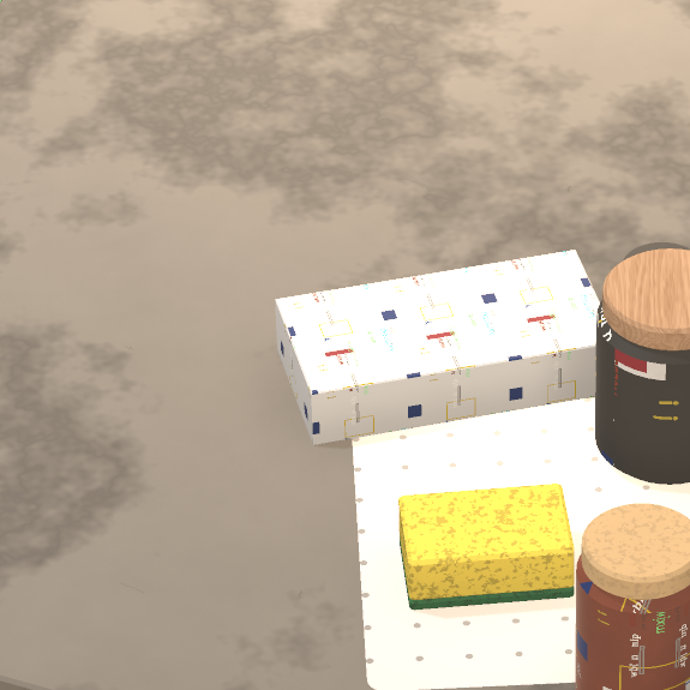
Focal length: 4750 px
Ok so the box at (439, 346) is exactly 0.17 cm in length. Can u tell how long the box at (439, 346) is It looks closer to 0.17 meters, so I'd double-check that 0.17 cm.
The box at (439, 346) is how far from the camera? 2.6 meters
